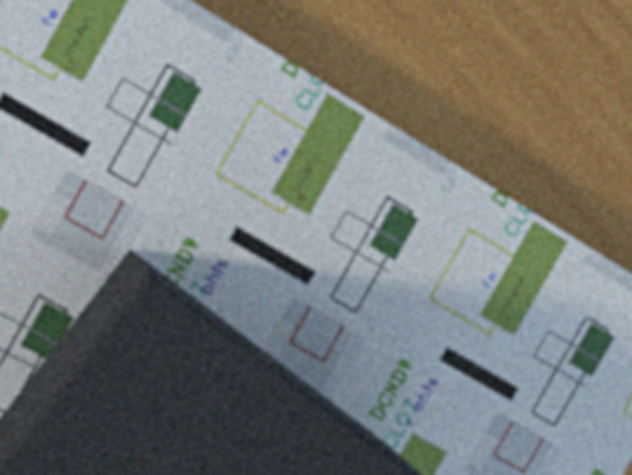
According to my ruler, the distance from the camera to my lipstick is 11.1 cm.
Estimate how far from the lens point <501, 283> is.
28.4 cm
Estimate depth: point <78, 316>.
26.3 cm
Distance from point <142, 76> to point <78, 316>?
5.1 cm
